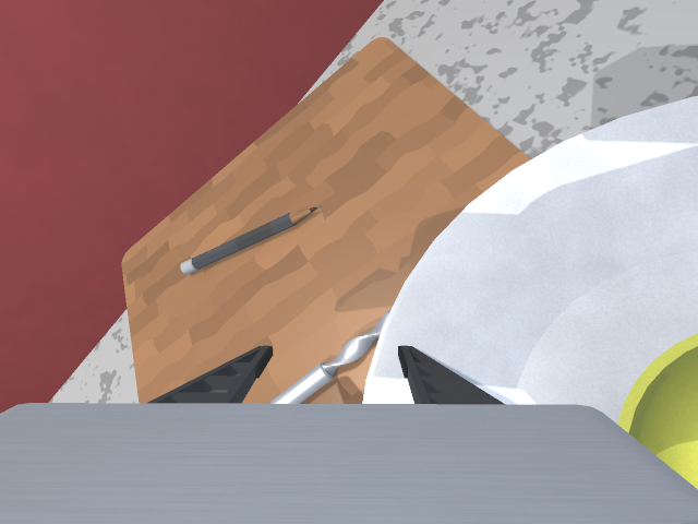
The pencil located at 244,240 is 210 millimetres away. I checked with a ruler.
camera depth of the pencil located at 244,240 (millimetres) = 210
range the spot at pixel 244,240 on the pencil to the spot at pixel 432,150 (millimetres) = 104
